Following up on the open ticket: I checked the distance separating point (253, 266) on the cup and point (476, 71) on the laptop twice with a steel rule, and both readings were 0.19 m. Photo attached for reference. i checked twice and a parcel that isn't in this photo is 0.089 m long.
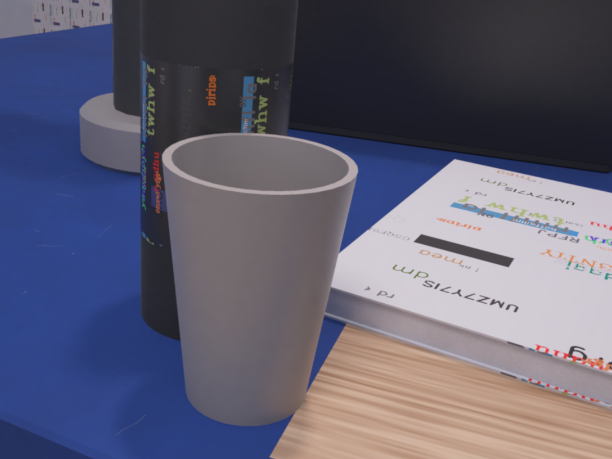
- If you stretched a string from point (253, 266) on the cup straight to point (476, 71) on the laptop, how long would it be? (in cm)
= 19
